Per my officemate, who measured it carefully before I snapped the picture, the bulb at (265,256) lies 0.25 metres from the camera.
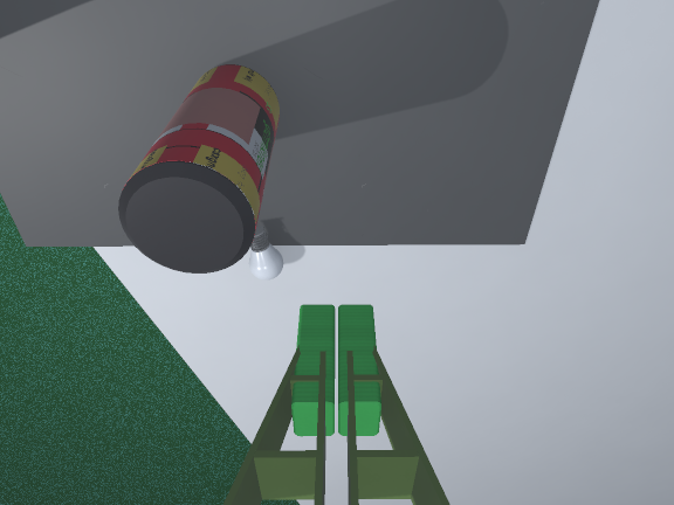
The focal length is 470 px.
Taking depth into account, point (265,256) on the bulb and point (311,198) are 0.04 metres apart.
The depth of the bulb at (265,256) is 0.25 metres.
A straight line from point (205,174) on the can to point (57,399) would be 1.32 metres long.
